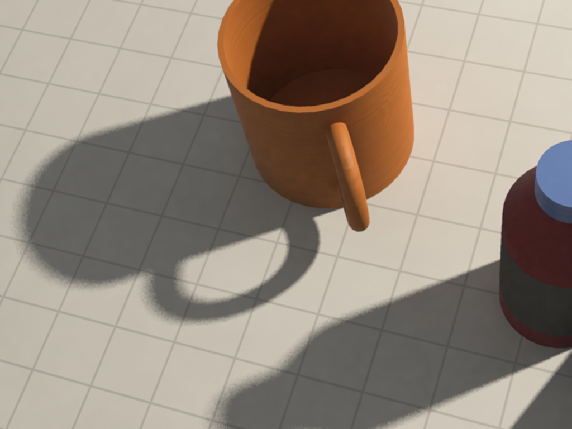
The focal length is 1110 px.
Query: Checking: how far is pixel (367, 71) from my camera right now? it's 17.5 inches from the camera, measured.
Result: 17.5 inches
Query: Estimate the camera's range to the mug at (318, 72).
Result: 17.7 inches
